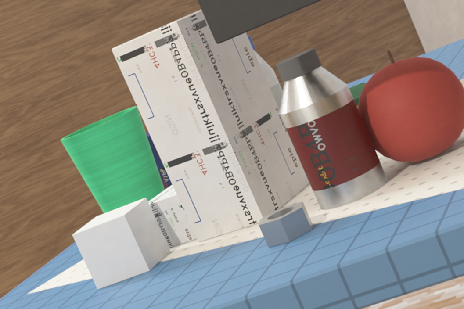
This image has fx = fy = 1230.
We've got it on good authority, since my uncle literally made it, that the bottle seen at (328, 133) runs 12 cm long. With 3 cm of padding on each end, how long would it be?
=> 18 cm
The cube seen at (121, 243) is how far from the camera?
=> ~101.8 cm
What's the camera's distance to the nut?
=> ~89.8 cm
